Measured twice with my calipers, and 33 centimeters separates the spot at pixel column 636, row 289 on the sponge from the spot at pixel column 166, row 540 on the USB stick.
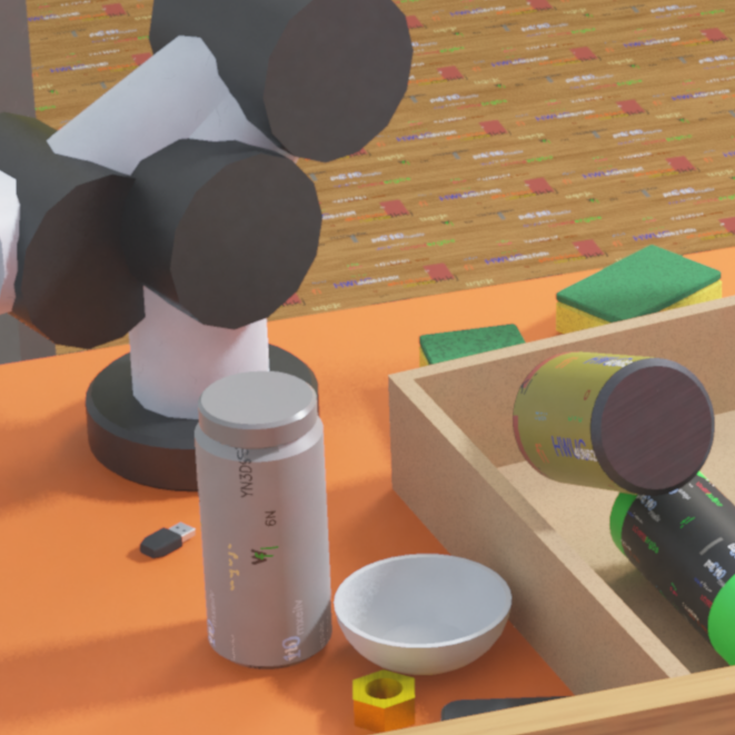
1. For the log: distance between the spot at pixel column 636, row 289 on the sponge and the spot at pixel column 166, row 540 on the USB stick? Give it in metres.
0.33
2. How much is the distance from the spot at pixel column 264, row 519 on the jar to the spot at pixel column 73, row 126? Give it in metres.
0.27
